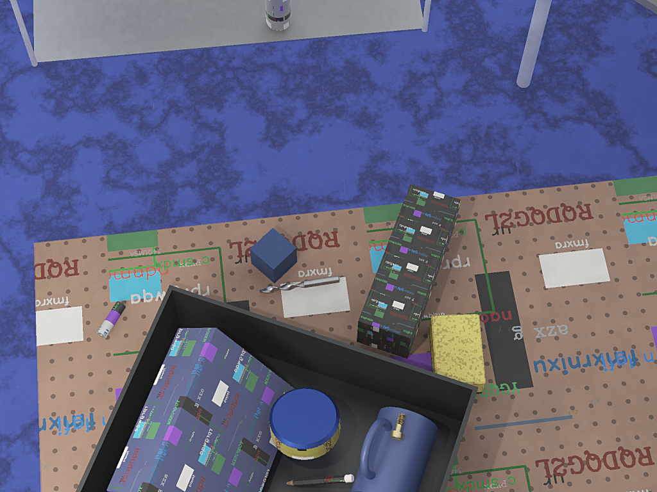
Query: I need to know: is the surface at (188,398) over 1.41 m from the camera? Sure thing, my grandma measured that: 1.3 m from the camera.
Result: No
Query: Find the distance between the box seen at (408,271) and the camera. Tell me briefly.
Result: 1.46 m from the camera.
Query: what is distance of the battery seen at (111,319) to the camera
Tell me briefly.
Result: 1.48 m.
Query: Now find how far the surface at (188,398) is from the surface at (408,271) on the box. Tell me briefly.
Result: I get 0.31 m.
